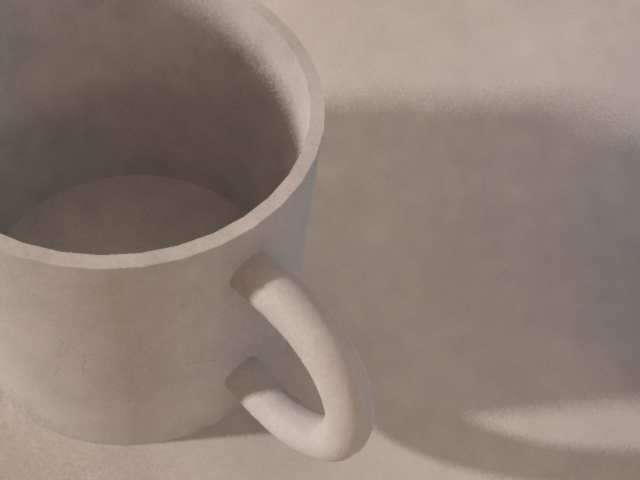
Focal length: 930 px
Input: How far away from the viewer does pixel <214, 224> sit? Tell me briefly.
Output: About 26.1 cm.
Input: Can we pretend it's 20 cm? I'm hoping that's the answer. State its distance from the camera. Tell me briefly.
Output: 26.1 cm, roughly.
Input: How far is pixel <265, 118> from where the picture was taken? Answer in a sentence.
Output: Pixel <265, 118> sits about 22.8 cm away.
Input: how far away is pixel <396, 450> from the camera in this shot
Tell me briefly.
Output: Approximately 23.1 cm.
